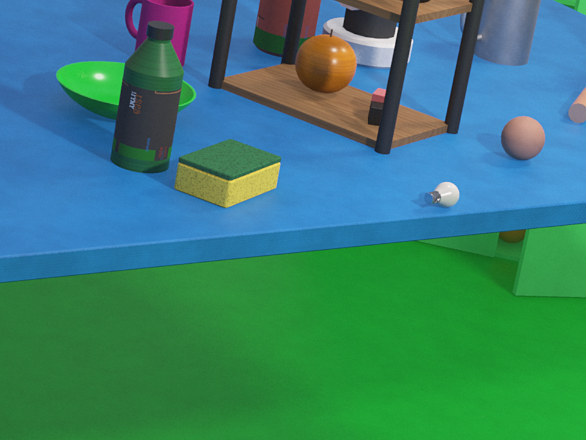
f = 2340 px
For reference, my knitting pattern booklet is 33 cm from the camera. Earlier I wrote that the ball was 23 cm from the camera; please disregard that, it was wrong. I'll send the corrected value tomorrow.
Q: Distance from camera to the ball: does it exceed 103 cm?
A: Yes.
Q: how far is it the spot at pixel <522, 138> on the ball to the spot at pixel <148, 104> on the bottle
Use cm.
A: 52 cm.
